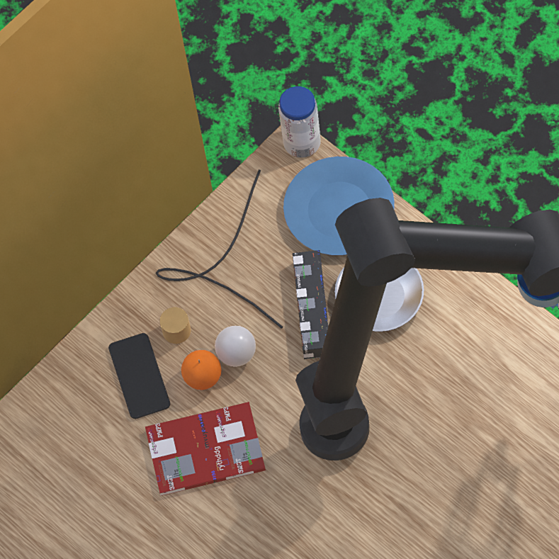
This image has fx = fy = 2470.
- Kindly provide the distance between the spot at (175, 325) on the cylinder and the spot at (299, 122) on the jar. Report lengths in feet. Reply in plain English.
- The distance is about 1.3 feet.
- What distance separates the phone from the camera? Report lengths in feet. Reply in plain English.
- 13.6 feet from the camera.
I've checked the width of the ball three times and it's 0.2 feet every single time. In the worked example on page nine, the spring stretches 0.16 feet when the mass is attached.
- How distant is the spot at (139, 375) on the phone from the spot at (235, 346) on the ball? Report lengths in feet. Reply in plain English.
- 0.5 feet
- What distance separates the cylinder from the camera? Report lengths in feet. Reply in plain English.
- That's 12.3 feet.
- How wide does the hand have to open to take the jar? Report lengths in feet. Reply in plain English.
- 0.2 feet
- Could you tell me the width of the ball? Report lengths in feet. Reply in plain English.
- 0.2 feet
